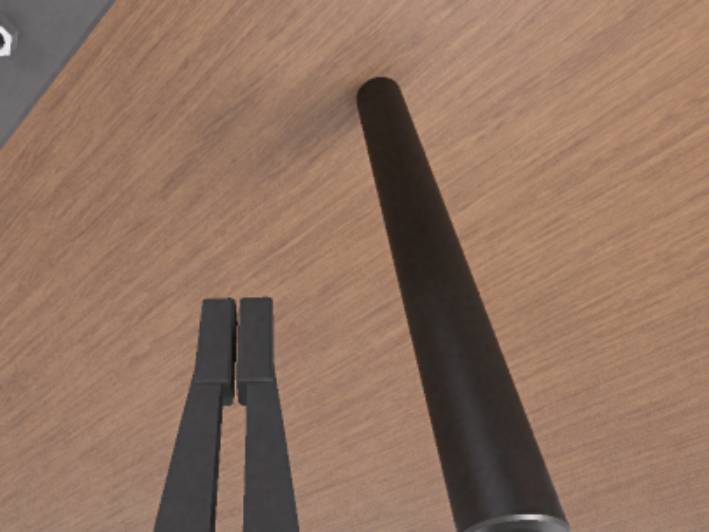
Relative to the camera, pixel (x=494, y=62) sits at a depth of 40.7 in.
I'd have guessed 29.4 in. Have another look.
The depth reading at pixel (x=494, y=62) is 40.7 in.
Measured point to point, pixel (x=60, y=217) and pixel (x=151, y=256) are 9.1 in apart.
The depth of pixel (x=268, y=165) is 44.7 in.
